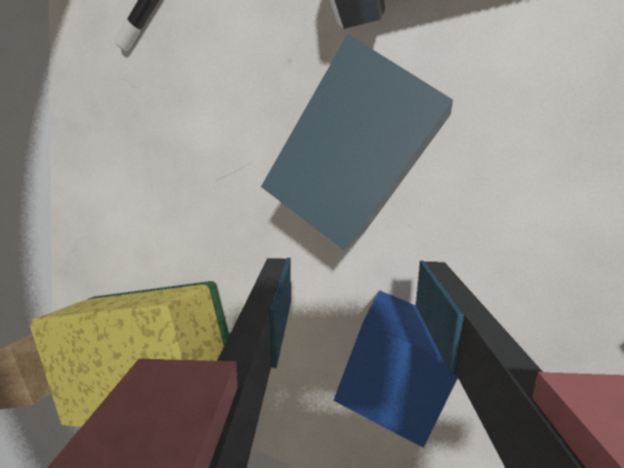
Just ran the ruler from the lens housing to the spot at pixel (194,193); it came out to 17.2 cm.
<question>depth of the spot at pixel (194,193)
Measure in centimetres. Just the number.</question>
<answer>17.2</answer>
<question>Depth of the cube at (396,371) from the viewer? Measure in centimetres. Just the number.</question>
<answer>11.7</answer>
